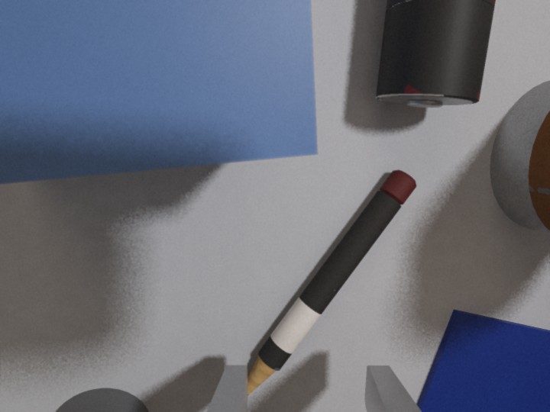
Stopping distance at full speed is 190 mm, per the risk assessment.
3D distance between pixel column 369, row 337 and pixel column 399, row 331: 12 mm
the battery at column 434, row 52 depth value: 90 mm
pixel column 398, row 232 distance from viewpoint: 125 mm
